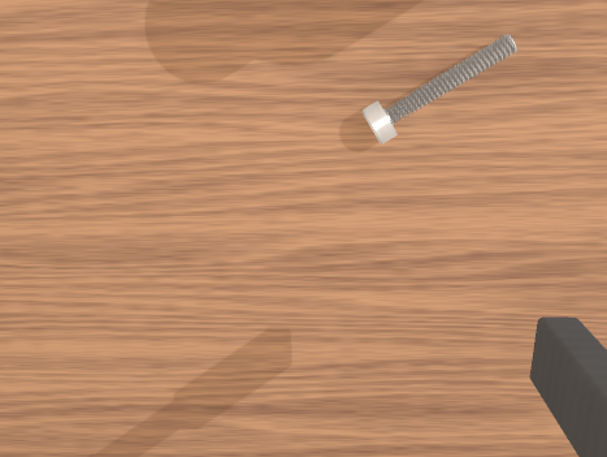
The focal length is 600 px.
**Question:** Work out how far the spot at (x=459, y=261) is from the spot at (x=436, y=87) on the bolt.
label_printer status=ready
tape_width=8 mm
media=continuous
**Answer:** around 55 mm

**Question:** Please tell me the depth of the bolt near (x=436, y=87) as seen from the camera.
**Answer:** around 166 mm

